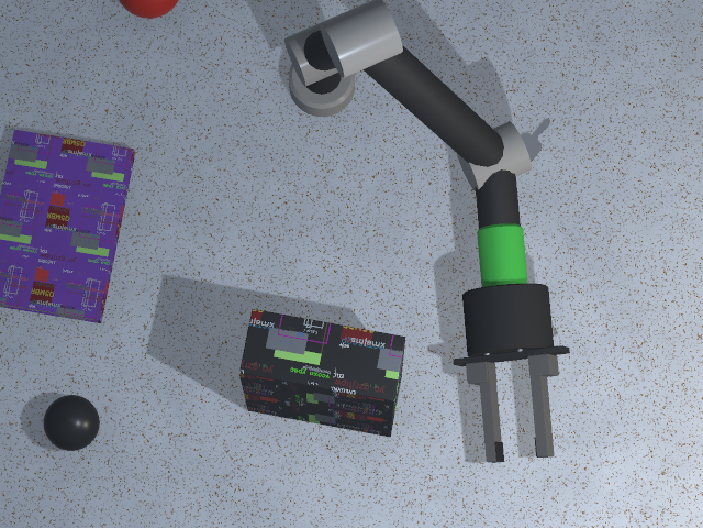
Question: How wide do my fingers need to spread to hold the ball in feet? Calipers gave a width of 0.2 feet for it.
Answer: 0.2 feet

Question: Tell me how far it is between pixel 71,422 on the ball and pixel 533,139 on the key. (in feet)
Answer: Approx. 2.1 feet

